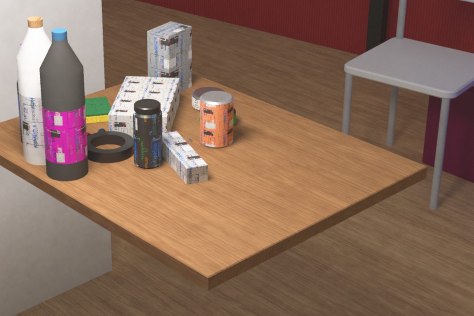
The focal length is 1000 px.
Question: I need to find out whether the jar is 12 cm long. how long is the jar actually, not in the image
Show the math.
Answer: Depth ≈ 208.6 cm
Edges: (146, 98), (148, 168)
Apparent size = √((148 − 146)² + (168 − 98)²) = 70 px
Actual size = depth × apparent size / focal length = 208.6 × 70 / 1000 = 14.6 cm
